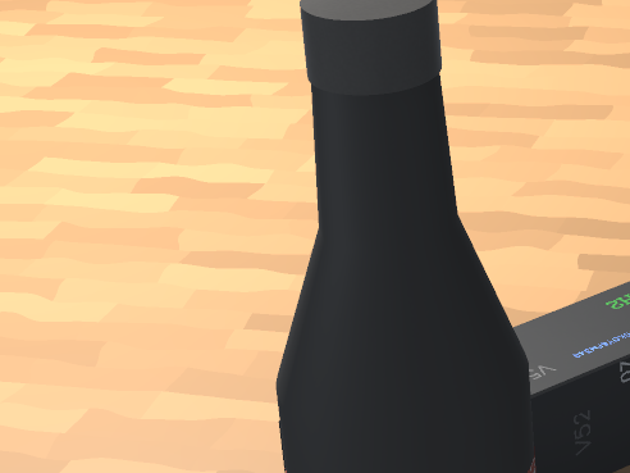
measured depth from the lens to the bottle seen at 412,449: 54 cm.
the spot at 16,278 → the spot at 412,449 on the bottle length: 45 cm.
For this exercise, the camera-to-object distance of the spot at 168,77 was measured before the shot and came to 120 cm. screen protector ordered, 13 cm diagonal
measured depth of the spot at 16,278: 100 cm.
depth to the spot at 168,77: 120 cm.
